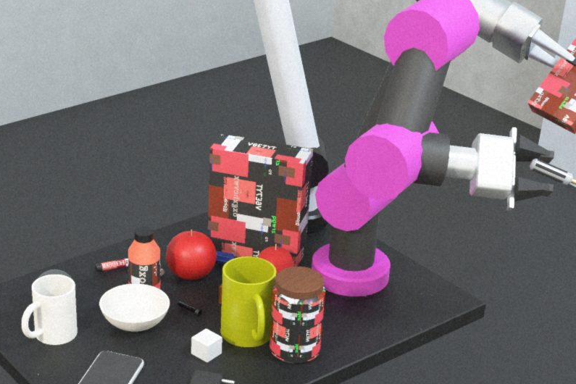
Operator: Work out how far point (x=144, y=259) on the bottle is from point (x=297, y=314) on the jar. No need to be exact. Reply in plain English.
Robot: Roughly 0.3 m.
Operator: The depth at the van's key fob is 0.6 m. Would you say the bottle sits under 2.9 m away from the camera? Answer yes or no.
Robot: yes
